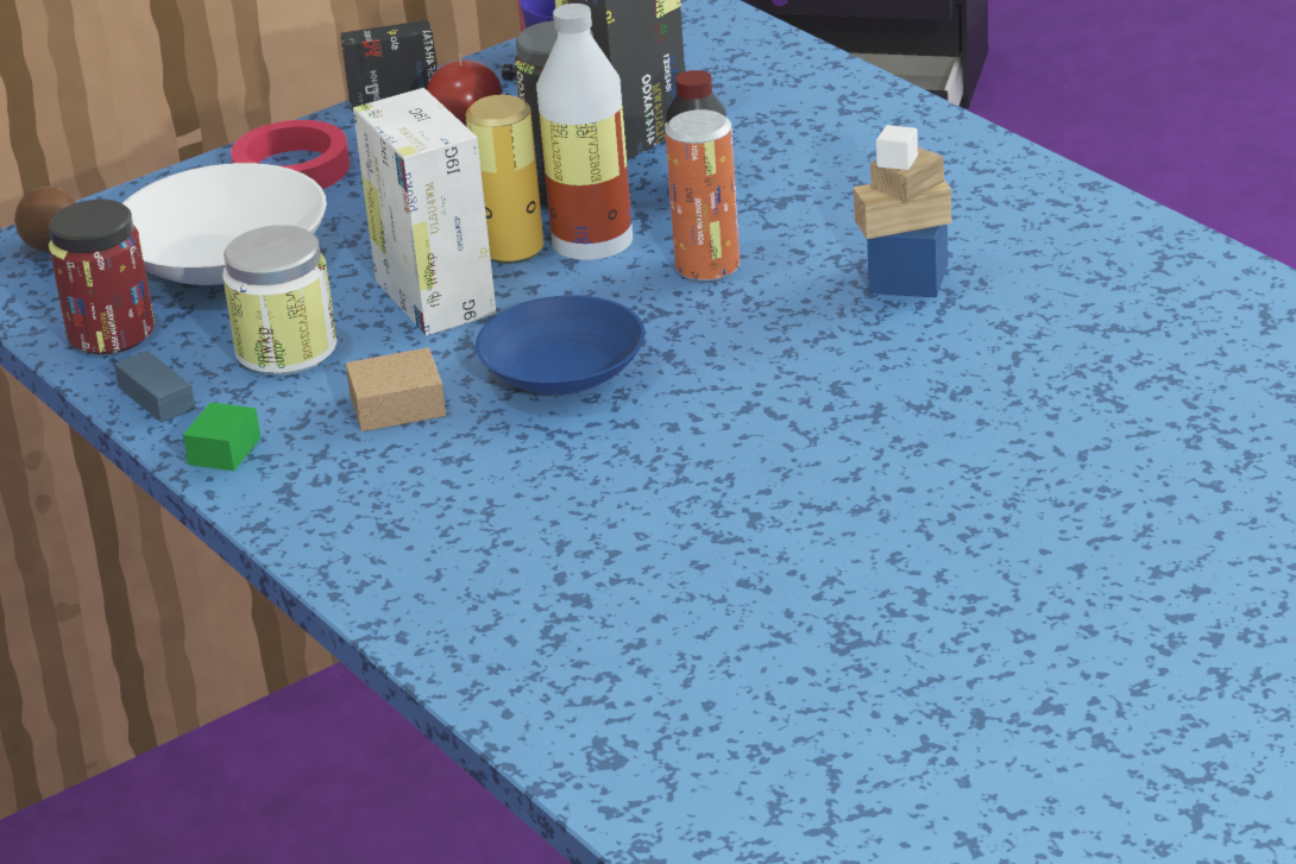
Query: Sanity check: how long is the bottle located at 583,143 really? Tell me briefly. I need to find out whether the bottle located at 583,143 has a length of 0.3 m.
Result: Looks like 0.22 m.
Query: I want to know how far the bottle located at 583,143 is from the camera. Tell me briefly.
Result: Around 2.52 m.
